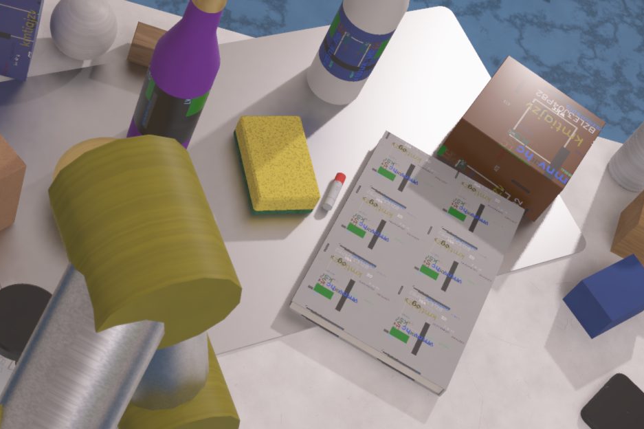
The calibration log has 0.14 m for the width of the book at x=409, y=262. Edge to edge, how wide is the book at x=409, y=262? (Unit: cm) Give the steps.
Real size ≈ 14.0 cm (as stated)
No estimate is needed, so the answer is 14.0 cm.
